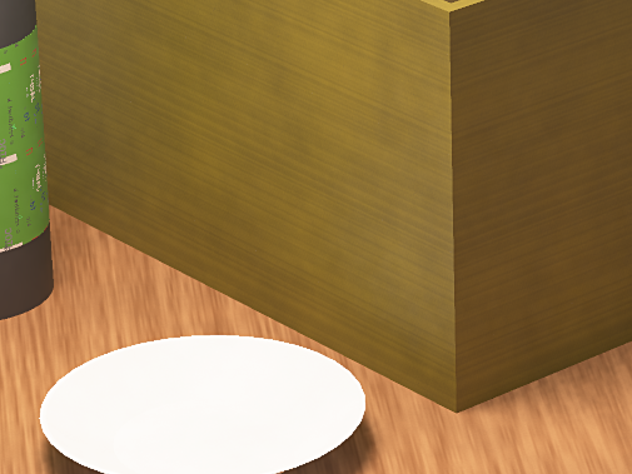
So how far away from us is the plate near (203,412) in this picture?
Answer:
~200 centimetres.
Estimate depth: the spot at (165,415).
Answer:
~200 centimetres.
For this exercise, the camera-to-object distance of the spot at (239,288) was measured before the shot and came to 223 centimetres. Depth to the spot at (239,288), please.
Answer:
223 centimetres.
